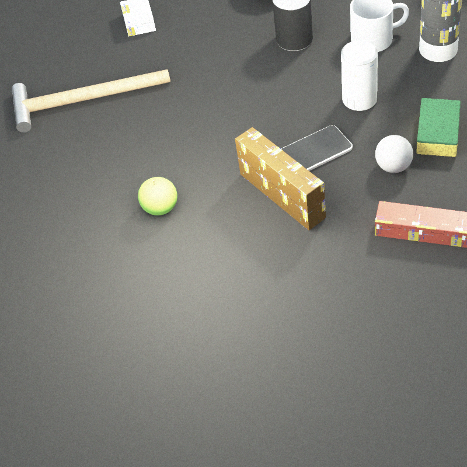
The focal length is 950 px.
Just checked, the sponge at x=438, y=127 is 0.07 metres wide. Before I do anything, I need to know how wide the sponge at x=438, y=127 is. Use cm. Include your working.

Physical span = 7.0 cm, as given
So the width is 7.0 cm.
